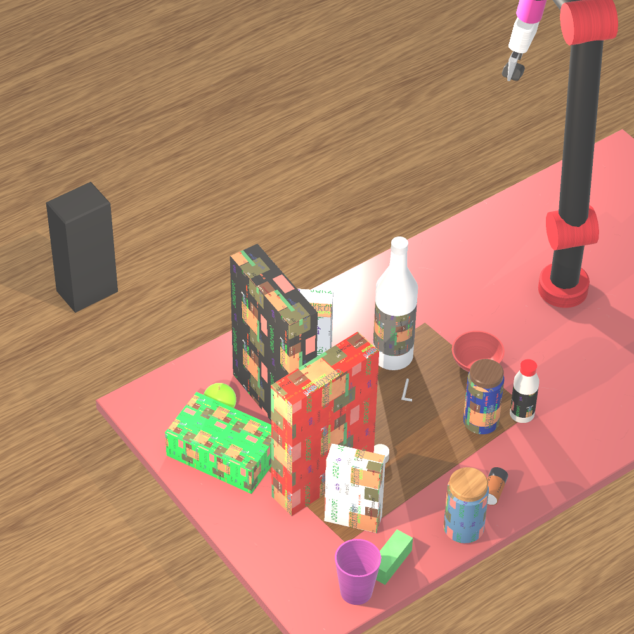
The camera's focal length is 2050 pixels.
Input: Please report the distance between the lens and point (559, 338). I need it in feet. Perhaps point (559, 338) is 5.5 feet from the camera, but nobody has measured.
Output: Approximately 12.7 feet.
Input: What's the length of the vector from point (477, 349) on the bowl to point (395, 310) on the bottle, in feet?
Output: Approximately 0.8 feet.
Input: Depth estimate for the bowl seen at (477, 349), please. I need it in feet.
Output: Approximately 12.6 feet.
